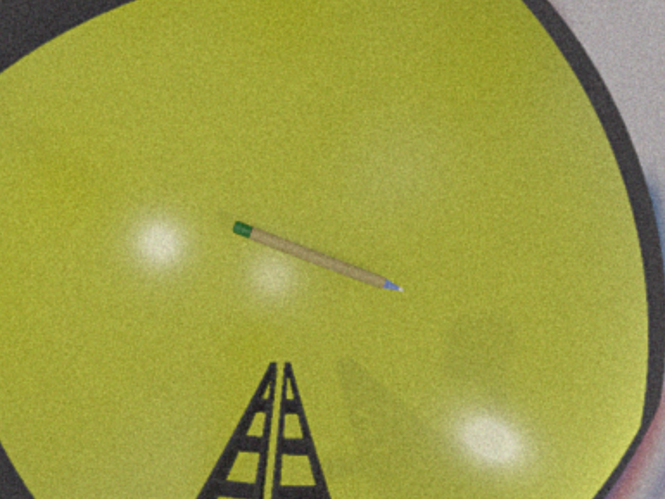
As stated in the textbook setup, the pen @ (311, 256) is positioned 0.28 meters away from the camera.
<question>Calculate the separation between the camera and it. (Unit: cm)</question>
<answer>28</answer>
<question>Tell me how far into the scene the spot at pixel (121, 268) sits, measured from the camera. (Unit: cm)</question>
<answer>24.4</answer>
